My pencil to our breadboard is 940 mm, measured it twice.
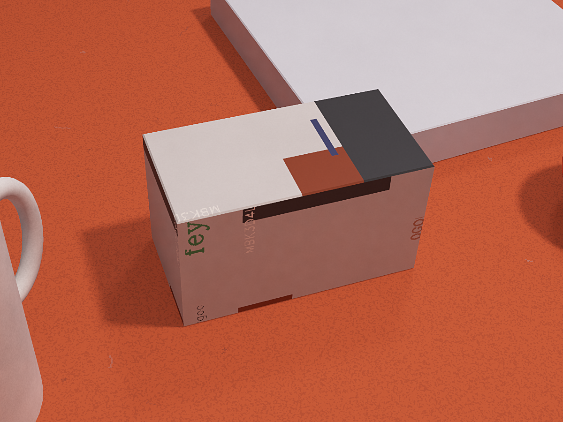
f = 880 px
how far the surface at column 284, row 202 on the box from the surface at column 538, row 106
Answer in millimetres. 226 mm.
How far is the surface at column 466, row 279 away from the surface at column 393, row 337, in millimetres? 61 mm.
